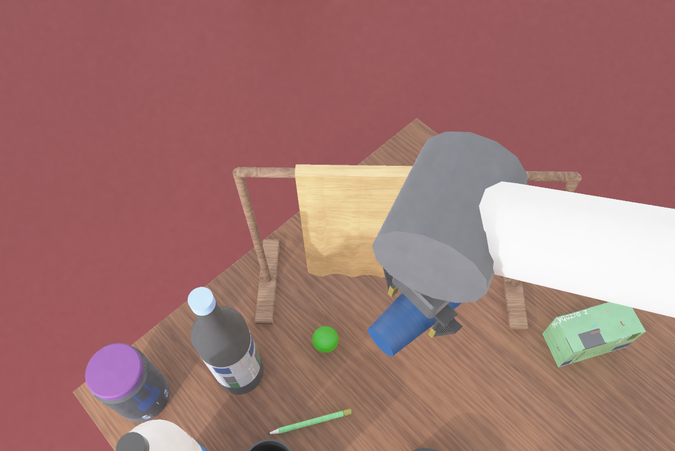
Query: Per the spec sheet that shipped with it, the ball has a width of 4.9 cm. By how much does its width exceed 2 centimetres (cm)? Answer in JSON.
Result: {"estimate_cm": 2.9}
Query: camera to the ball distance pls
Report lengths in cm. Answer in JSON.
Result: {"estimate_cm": 110.5}
